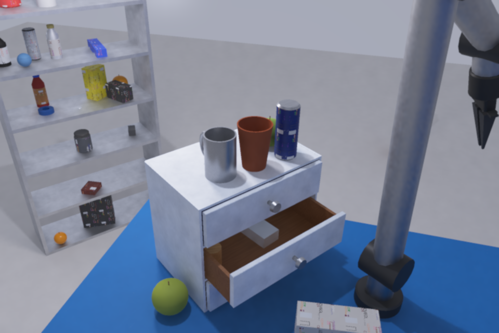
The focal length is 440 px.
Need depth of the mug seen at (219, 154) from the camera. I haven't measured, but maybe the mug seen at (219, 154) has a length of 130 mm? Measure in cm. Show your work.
True size ≈ 12.1 cm
Endpoints: (218, 126), (218, 182)
Apparent size = 182 - 126 = 56 px
Distance = focal length · true size / apparent size = 440 · 12.1 / 56 = 95.1 cm
